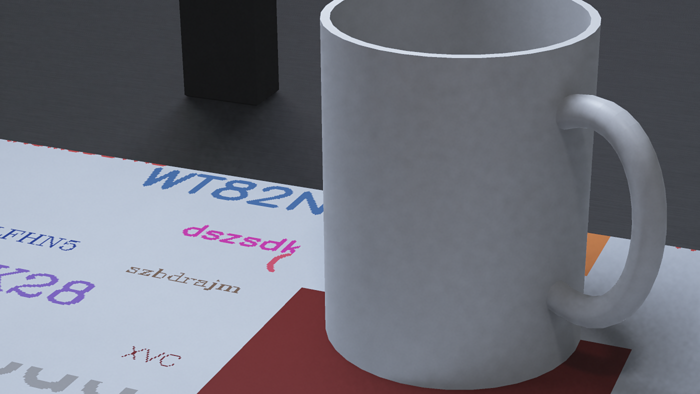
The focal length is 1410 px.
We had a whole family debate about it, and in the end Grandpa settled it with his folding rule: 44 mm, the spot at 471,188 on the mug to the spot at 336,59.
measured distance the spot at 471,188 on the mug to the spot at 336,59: 44 mm
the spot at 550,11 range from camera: 365 mm
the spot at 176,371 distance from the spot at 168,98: 1659 mm
